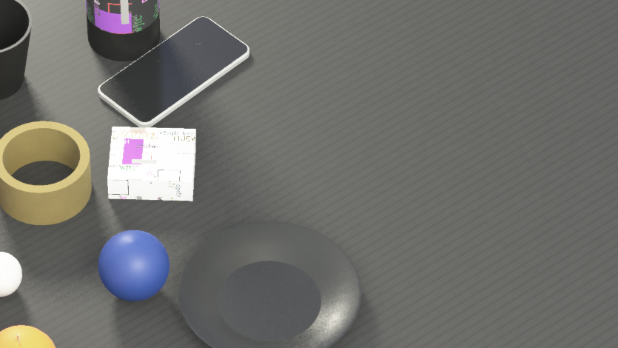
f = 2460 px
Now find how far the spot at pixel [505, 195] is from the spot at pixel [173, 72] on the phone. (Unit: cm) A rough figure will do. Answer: That's roughly 37 cm.
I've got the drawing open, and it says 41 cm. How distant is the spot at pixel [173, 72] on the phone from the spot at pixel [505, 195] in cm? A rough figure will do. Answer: 41 cm, going by the figure you gave.
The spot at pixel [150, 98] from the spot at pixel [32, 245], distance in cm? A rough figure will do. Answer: I get 24 cm.
